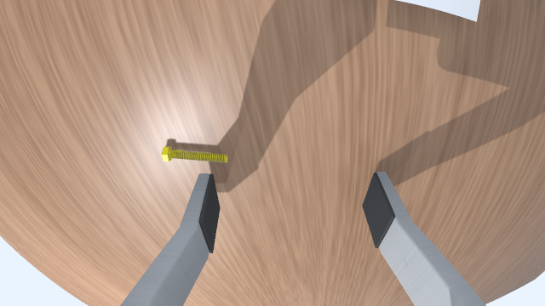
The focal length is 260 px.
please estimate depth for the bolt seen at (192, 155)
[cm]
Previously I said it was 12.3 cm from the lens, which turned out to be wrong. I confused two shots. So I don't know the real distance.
~10.7 cm
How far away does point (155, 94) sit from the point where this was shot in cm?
~9.4 cm
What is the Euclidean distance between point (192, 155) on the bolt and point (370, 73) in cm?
~8 cm
